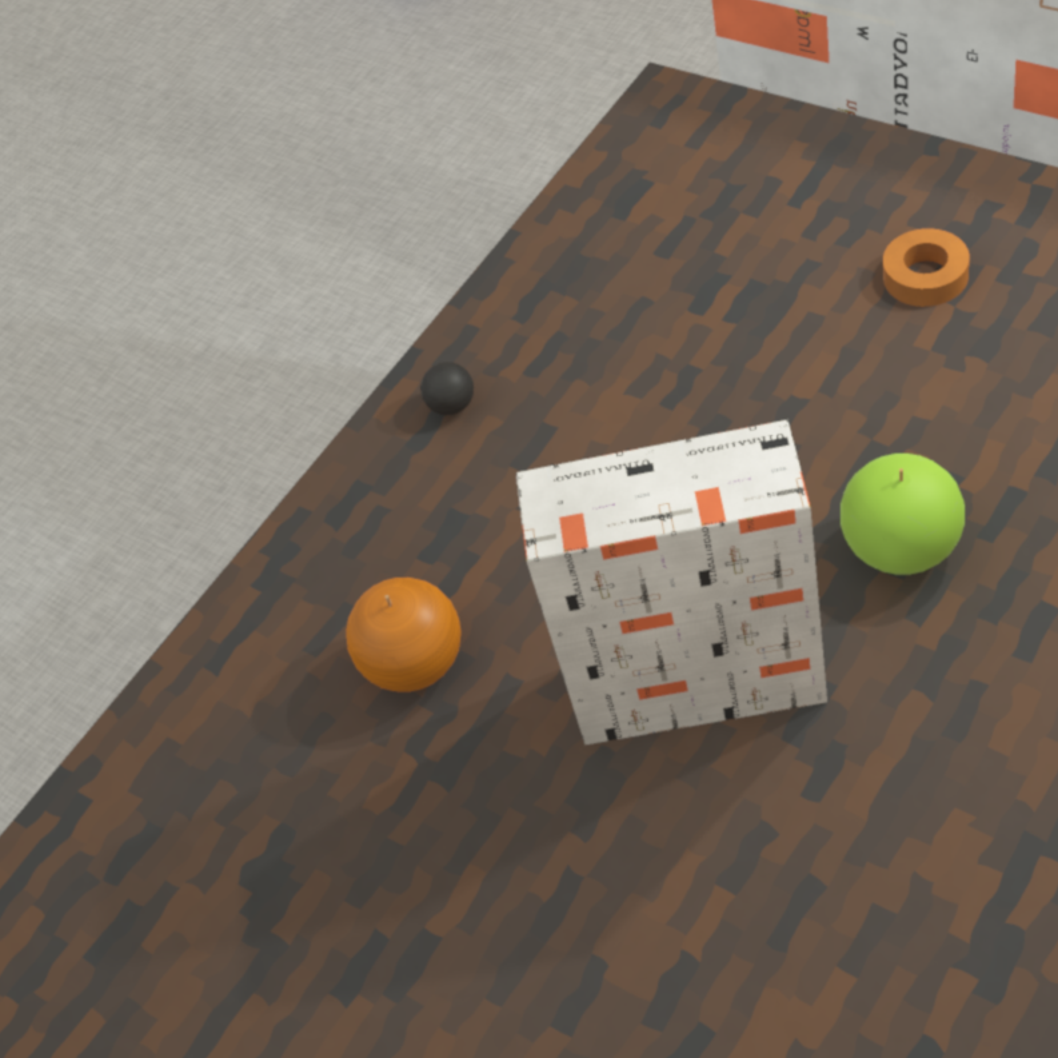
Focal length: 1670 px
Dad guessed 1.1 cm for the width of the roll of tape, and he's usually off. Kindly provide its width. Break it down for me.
Distance from the camera ~ 122.5 cm
Endpoints: (883, 267), (967, 267)
Size in pixels = 967 - 883 = 84 px
Real size = distance from the camera * size in pixels / focal length = 122.5 * 84 / 1670 = 6.2 cm
